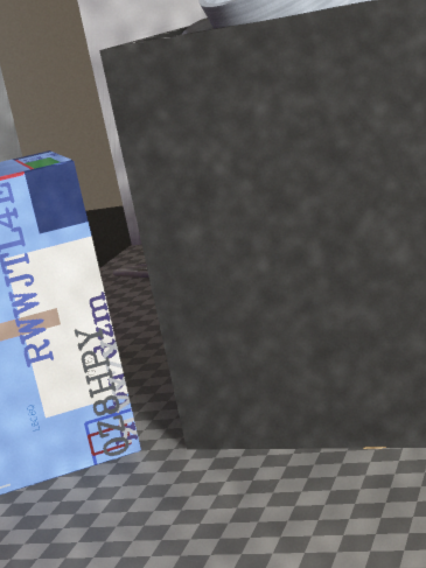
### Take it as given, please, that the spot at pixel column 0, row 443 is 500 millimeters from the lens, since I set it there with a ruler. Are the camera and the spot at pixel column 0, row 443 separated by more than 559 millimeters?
No

